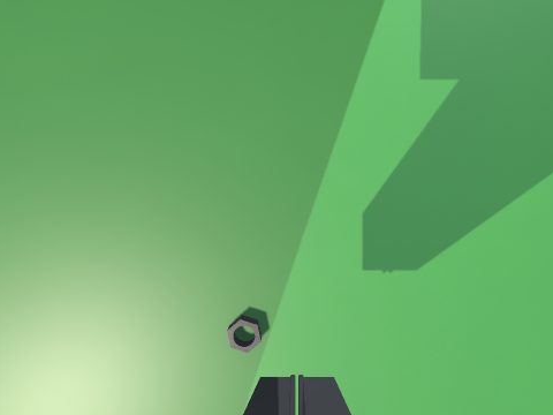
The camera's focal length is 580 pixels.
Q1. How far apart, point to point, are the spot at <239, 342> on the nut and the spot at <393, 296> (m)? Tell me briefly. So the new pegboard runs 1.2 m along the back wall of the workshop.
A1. Estimated: 0.05 m.

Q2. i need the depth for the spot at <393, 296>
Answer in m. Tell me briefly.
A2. Somewhere near 0.18 m.

